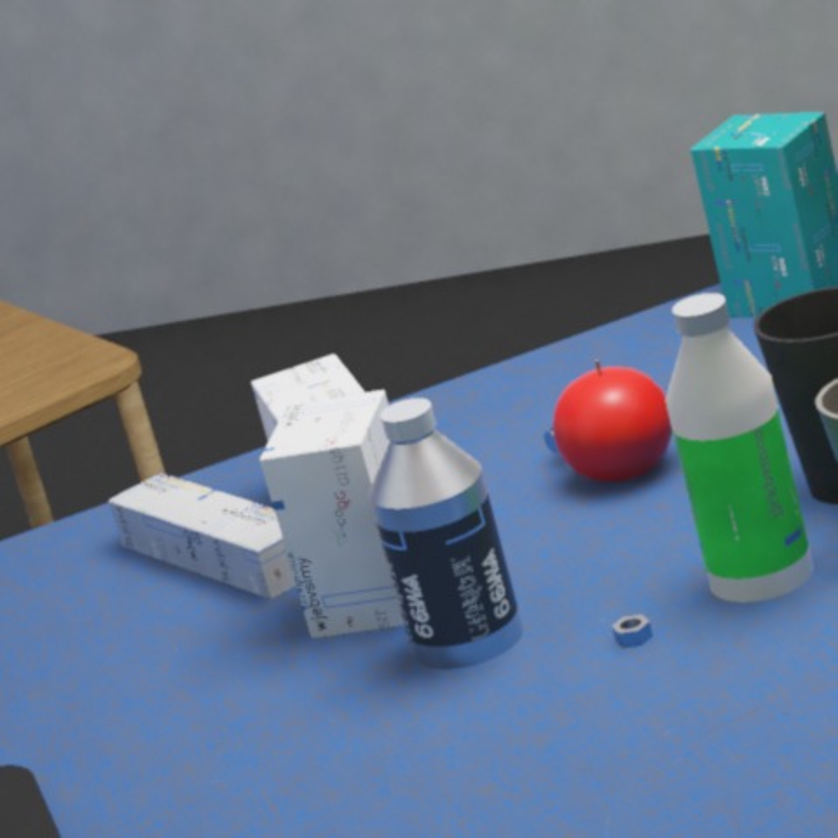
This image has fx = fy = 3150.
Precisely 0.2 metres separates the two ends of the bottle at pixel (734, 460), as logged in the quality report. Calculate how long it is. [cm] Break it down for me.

True size ≈ 20.0 cm (from the question)
Answer: 20.0 cm
